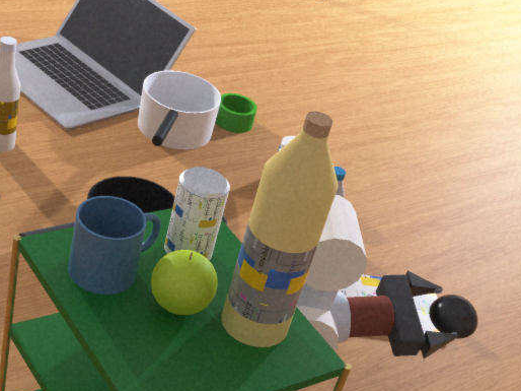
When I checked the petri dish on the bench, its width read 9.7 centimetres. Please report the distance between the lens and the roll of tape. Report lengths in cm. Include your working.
Real size ≈ 8.2 cm
Edge pixels: (219, 109), (254, 117)
Apparent size = √((254 - 219)² + (117 - 109)²) = 36 px
Focal length ≈ 990 px
Depth = focal length · real size / apparent size = 990 · 8.2 / 36 = 225.5 cm
